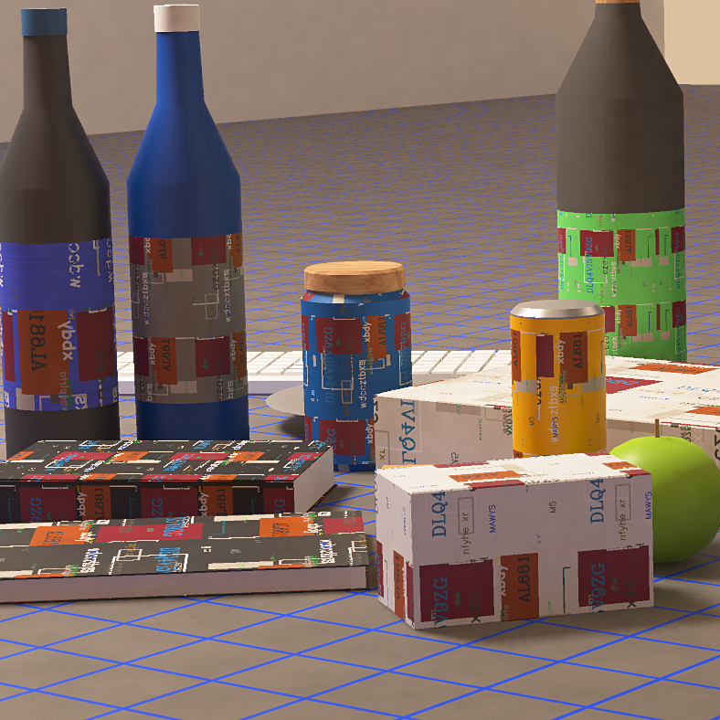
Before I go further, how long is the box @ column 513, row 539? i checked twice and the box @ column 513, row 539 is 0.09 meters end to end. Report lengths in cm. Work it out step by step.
Physical span ≈ 9.0 cm (given)
There's nothing to calculate: the length is 9.0 cm.
